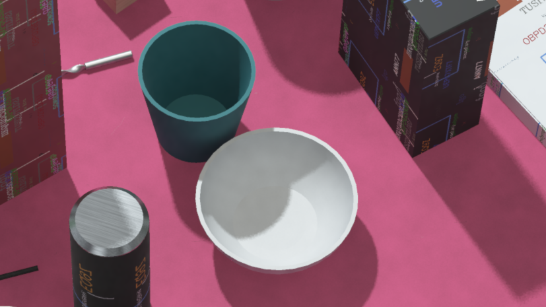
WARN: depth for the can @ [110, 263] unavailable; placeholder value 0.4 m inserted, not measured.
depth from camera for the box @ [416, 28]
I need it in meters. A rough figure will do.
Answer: 2 m
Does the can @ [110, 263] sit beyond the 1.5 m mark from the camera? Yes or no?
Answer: Yes
